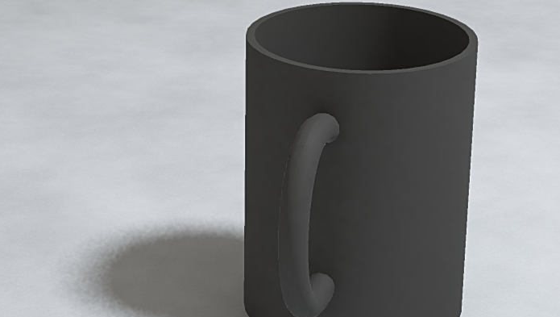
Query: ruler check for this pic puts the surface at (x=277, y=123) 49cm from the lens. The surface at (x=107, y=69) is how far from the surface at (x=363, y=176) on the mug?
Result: 28.2cm.
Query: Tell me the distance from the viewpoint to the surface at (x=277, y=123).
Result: 49cm.
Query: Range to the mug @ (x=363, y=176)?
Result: 48.5cm.
